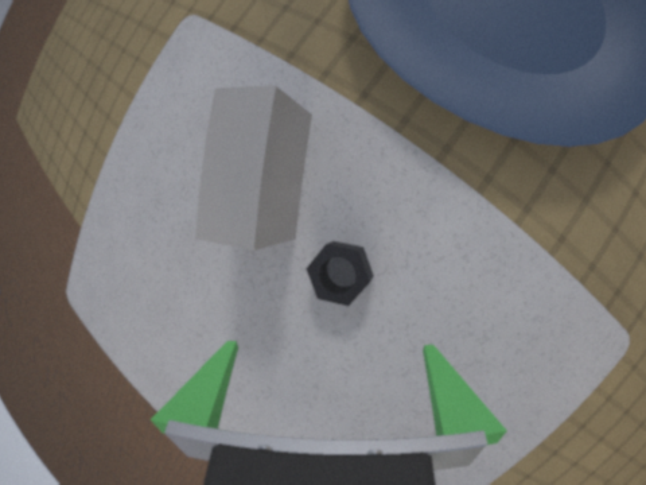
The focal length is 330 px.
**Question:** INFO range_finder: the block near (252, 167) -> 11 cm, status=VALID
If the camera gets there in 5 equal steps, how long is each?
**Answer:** That would be 2.2 cm.

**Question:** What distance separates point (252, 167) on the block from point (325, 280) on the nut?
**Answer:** It comes to 5.8 cm.

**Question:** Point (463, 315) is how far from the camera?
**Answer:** It's 13.3 cm away.

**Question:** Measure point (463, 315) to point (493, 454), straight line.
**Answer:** Straight line: 8.7 cm.

